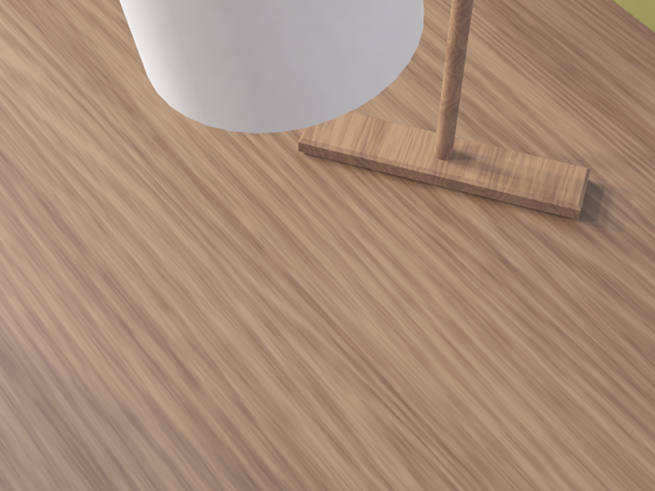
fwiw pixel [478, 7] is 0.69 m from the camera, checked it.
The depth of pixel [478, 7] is 0.69 m.
